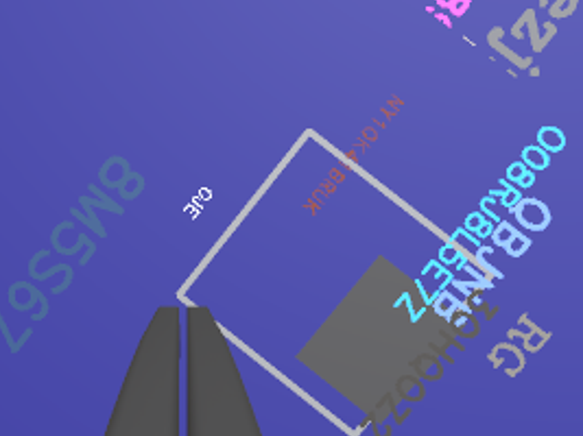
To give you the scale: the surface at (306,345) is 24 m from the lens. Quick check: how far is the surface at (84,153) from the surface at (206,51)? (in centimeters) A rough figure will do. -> 4 cm.
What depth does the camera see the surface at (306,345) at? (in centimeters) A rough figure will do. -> That 24 m doesn't fit this picture. I'd estimate 24 cm.
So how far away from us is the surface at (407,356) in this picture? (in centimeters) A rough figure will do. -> 24 cm.
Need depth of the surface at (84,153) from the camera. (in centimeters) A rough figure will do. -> 23 cm.
